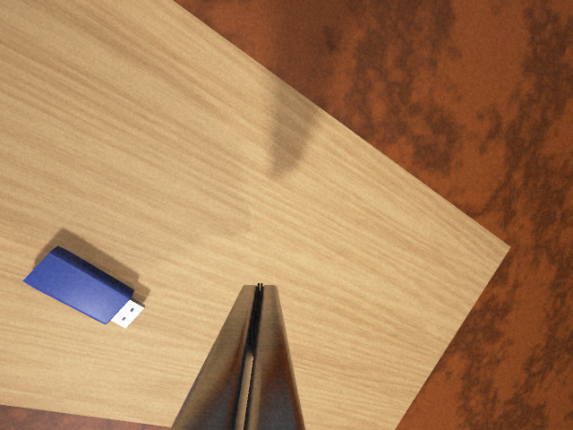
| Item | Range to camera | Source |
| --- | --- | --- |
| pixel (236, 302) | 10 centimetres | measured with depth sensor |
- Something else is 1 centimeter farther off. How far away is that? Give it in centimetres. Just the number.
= 11
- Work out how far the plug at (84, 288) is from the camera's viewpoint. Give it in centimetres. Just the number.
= 13
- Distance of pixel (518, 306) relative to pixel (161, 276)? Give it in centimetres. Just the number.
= 30.4
